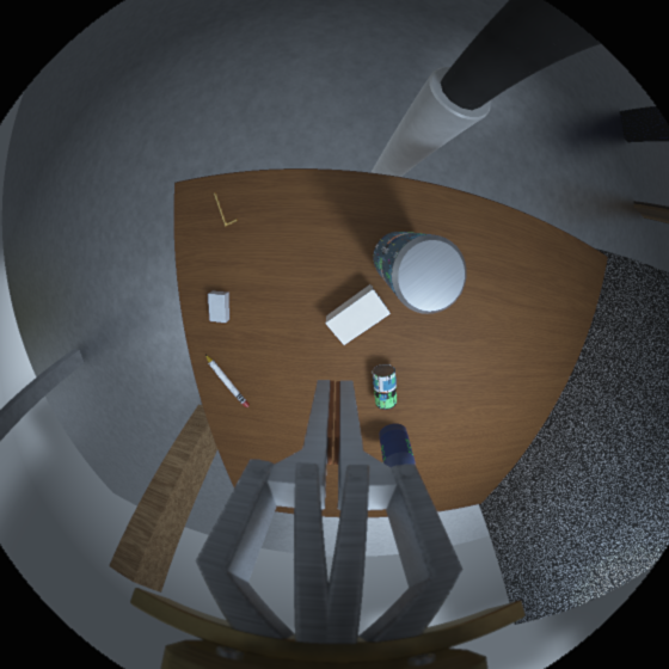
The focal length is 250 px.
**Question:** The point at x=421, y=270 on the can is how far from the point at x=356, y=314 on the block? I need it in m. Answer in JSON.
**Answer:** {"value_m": 0.127}

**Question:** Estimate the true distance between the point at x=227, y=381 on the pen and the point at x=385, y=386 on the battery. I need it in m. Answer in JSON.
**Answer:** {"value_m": 0.246}

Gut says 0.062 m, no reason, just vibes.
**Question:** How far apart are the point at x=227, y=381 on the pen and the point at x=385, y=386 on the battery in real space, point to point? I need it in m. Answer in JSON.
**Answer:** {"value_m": 0.246}

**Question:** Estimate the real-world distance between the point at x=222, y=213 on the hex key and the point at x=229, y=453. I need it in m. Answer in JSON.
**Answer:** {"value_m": 0.468}

